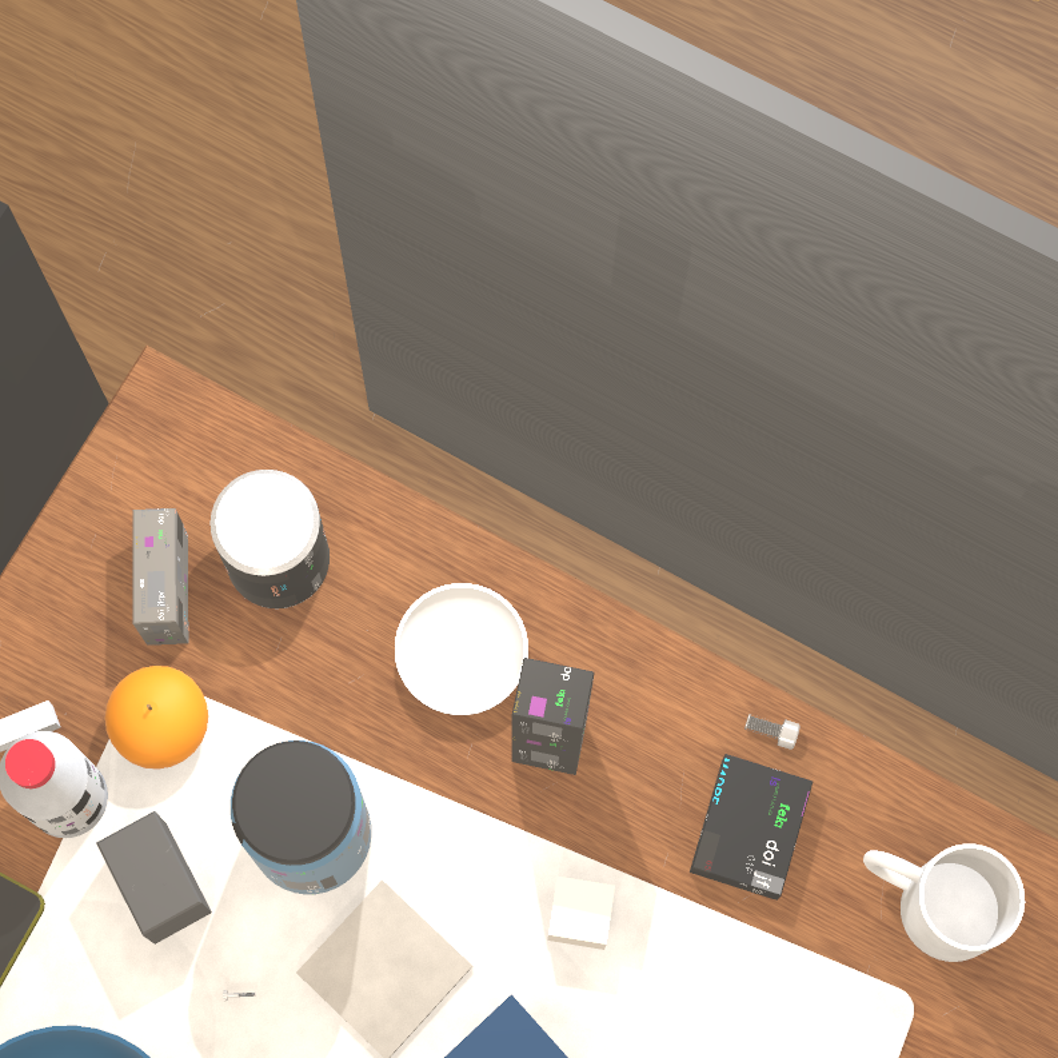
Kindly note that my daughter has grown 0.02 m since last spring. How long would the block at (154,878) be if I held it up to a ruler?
0.08 m.

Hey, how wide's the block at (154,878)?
0.05 m.

